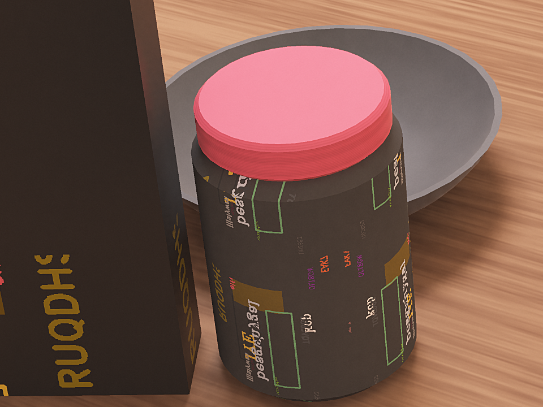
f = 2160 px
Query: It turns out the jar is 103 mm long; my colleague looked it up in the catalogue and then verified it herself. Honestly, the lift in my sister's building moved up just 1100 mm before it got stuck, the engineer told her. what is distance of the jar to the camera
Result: 593 mm.
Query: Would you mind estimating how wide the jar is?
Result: 59 mm.
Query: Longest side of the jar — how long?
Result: 103 mm.
